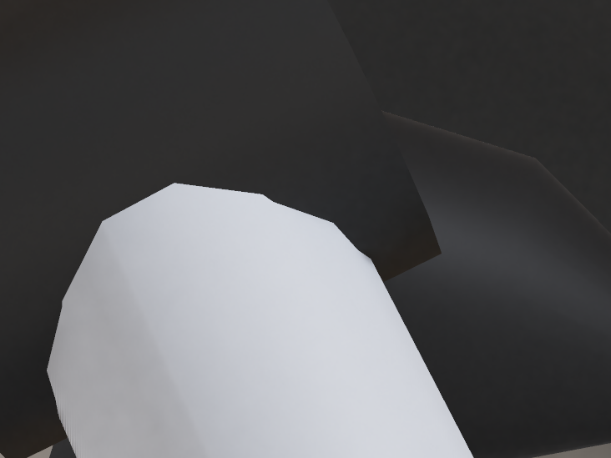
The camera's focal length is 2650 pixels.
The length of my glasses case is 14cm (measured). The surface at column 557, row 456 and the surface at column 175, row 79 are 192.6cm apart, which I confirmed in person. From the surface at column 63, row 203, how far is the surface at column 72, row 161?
Approx. 0.9cm
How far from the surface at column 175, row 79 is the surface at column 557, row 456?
192.6cm
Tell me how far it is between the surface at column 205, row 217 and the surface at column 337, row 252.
Approx. 2.9cm
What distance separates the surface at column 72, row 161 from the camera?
Approx. 53.7cm
